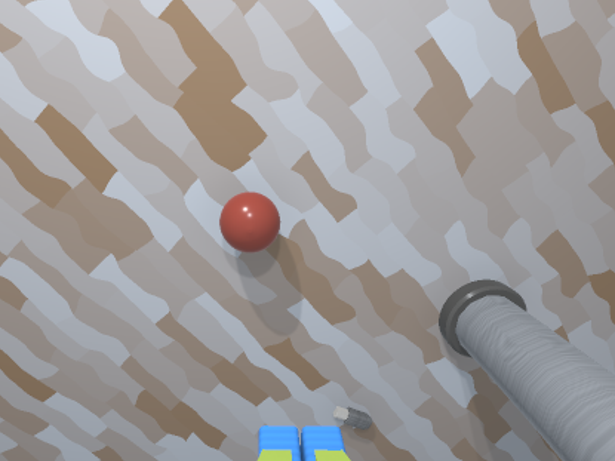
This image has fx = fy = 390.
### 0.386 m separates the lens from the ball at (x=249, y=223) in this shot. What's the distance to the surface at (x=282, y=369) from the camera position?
0.51 m.

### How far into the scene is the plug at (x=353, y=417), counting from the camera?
The depth is 0.527 m.

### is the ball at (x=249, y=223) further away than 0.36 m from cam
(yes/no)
yes

